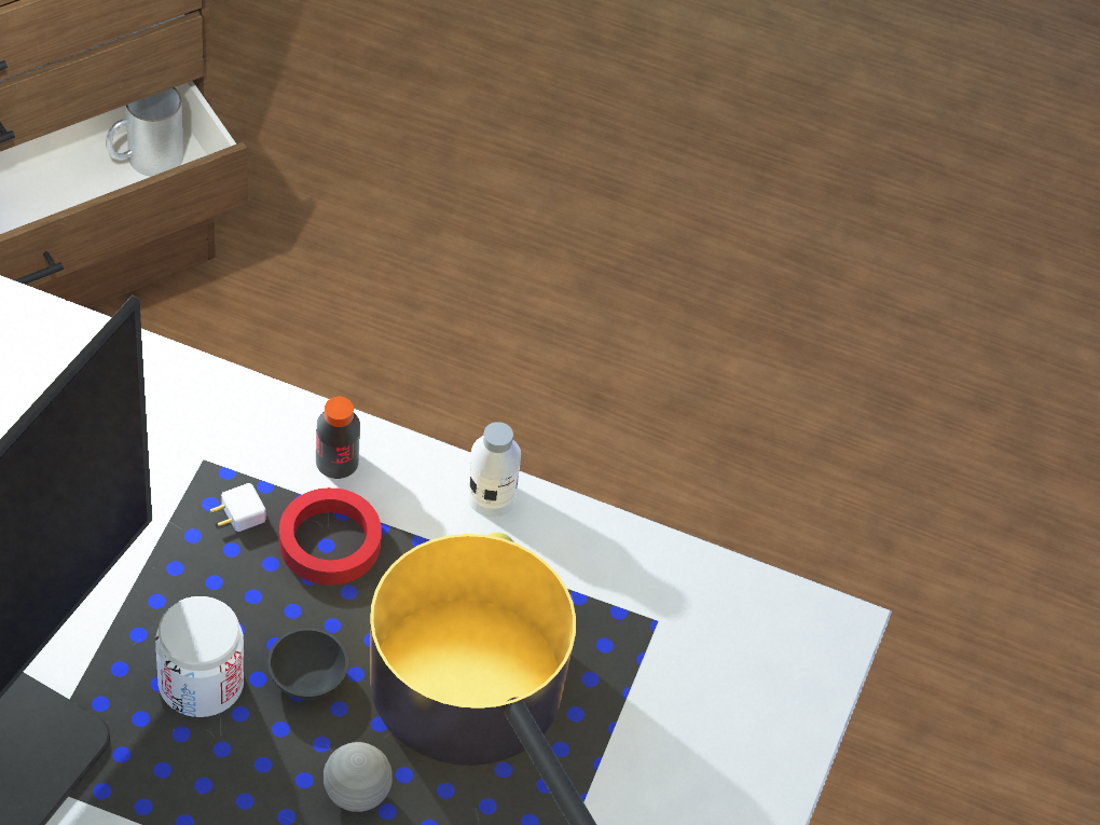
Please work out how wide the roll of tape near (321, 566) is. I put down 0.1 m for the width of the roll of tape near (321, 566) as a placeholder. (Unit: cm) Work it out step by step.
Depth: about 280.7 cm
Endpoints: (279, 536), (380, 536)
Span in pixels = 380 - 279 = 101 px
Focal length: about 2730 px
True span = depth * span in pixels / focal length = 280.7 * 101 / 2730 = 10.4 cm
